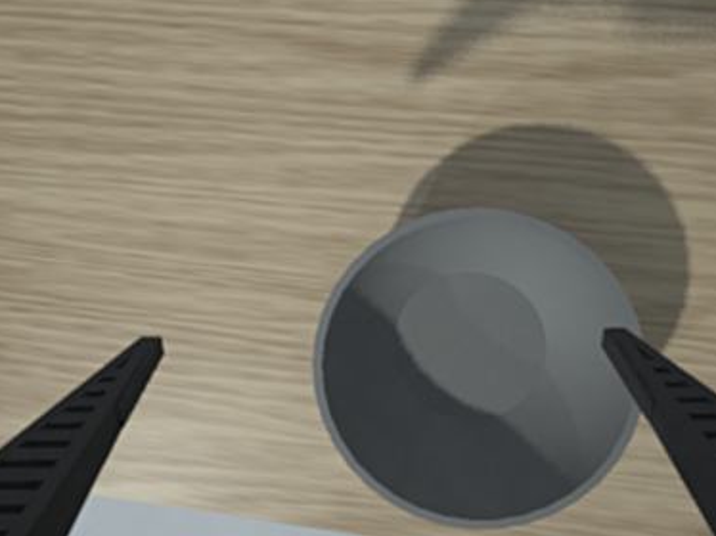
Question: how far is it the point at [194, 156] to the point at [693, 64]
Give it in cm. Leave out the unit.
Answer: 17.6

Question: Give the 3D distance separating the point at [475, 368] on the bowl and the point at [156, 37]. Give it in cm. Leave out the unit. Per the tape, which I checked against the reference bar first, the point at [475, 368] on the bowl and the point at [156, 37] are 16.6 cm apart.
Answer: 16.6

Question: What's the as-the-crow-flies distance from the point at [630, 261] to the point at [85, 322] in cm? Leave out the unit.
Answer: 20.2

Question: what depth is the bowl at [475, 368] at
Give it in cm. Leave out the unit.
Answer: 22.4

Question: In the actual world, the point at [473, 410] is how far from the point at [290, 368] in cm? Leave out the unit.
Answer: 6.9

